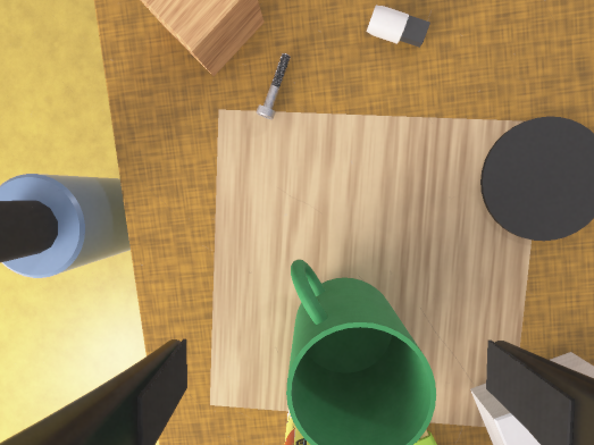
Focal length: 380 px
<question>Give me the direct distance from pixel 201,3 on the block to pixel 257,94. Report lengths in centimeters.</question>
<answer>8.2 centimetres</answer>
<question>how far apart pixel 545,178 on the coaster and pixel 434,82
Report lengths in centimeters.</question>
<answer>12 centimetres</answer>
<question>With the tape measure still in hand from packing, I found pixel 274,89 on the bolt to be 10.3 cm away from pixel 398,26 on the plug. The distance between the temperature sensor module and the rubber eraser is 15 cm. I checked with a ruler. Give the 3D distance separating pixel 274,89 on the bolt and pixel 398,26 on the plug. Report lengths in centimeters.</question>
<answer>10.3 centimetres</answer>
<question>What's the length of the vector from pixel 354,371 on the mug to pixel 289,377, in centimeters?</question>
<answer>12.5 centimetres</answer>
